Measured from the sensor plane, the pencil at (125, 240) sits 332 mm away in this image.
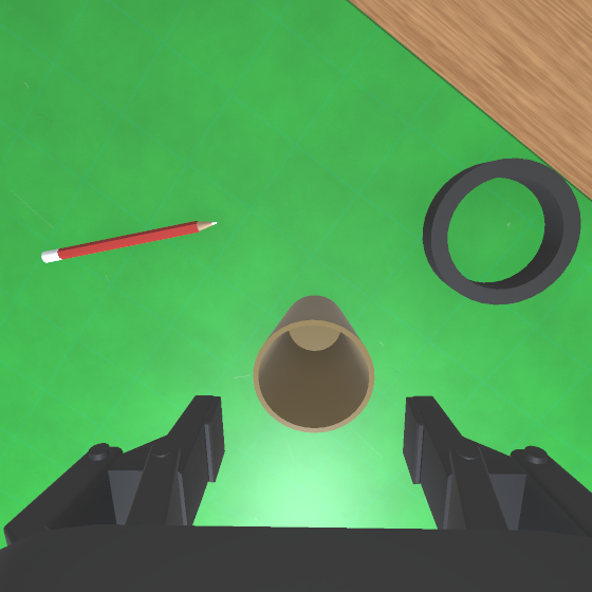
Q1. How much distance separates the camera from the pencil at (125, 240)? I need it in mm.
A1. 332 mm

